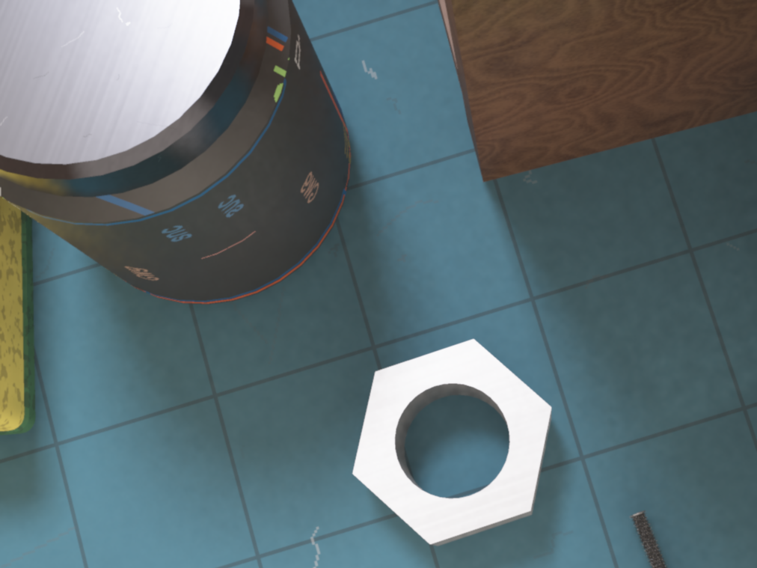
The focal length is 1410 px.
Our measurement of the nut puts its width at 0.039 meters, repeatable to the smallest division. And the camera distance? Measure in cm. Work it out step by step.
Real size = 3.9 cm (from the question)
Opposite edges: (363, 424), (542, 460)
Size in pixels = √((542 − 363)² + (460 − 424)²) = 183 px
Distance from the camera = focal length × real size ÷ size in pixels = 1410 × 3.9 ÷ 183 = 30.0 cm
